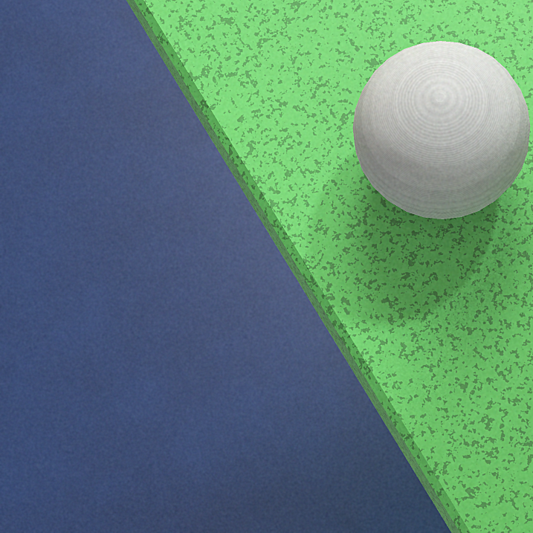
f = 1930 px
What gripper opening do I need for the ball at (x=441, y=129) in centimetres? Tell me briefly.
Around 4.2 centimeters, I'd say.
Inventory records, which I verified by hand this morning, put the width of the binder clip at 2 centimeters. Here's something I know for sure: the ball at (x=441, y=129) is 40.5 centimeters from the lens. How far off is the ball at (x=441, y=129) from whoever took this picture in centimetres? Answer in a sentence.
The camera is 40.5 centimeters from the ball at (x=441, y=129).
